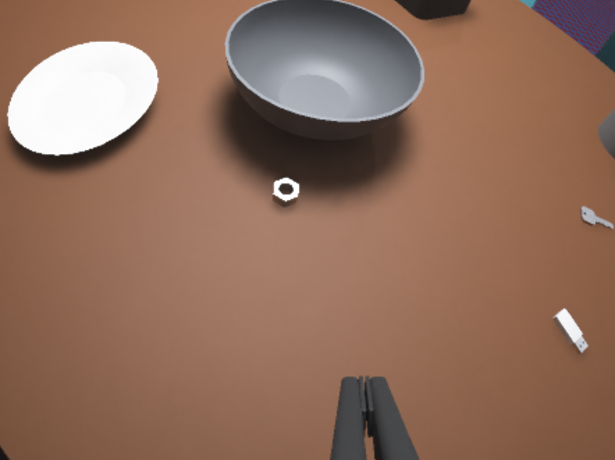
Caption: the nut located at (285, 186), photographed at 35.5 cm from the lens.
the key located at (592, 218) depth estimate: 39.7 cm
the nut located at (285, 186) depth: 35.5 cm
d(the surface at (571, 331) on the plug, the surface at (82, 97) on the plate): 49.5 cm
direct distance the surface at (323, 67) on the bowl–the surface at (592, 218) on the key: 32.6 cm
